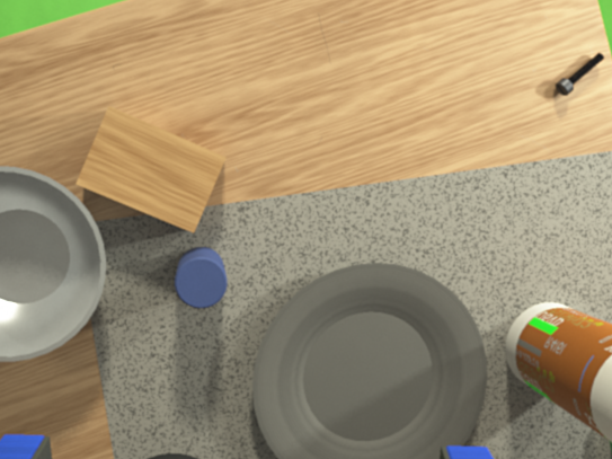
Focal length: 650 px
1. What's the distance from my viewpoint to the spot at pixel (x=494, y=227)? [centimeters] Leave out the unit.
45.5
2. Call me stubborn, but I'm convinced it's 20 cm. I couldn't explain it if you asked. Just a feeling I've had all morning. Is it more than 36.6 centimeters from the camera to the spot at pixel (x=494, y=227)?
Yep.
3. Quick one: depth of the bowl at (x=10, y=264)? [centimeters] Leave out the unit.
40.2
